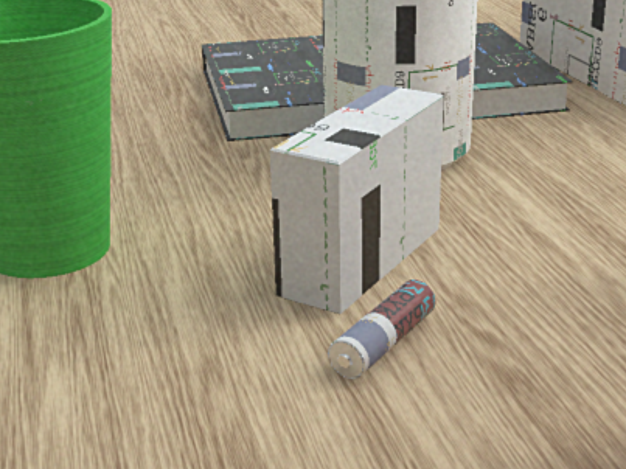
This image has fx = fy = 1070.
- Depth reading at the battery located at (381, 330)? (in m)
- 0.359 m
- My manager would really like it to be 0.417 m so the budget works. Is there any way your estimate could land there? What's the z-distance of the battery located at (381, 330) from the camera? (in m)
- 0.359 m
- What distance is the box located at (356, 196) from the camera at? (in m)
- 0.384 m
